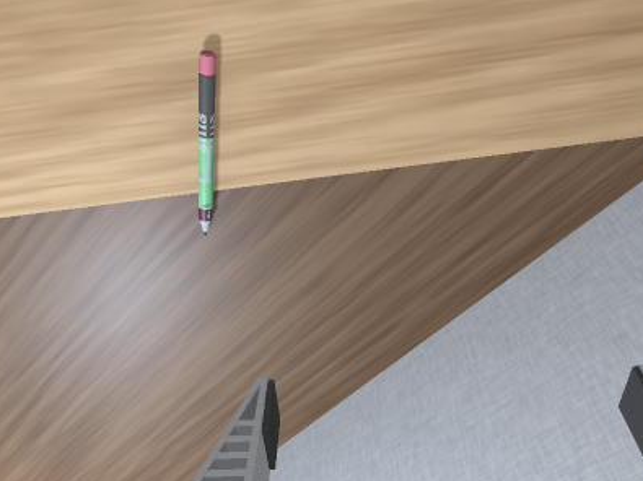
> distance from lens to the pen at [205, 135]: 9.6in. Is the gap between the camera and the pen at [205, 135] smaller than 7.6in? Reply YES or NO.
NO
